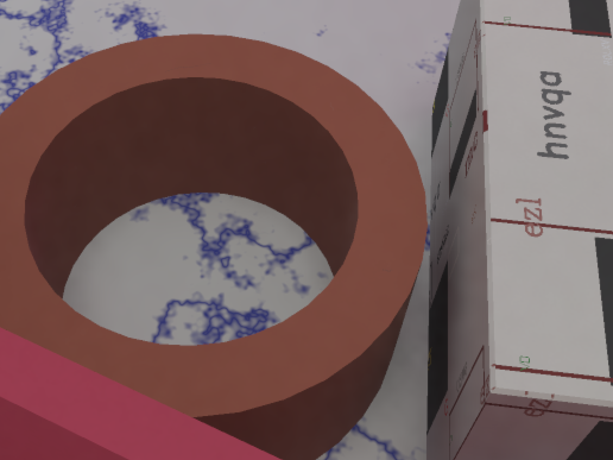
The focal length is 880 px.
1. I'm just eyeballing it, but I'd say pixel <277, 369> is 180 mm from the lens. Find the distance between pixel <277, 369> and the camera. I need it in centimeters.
17.7 cm
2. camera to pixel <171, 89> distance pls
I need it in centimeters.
22.5 cm
